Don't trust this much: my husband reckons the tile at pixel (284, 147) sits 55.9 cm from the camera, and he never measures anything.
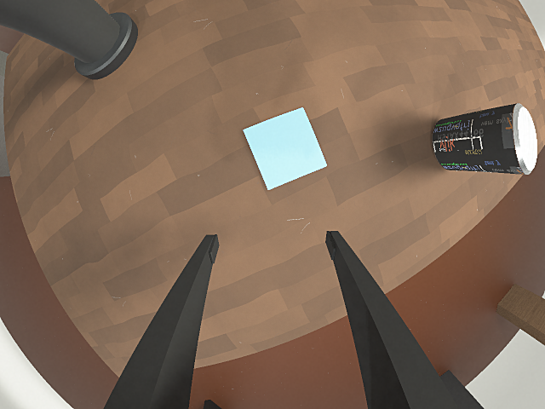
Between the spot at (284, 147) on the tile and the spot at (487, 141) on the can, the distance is 19.8 cm.
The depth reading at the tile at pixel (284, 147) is 20.2 cm.
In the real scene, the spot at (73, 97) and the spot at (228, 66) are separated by 20.6 cm, point to point.
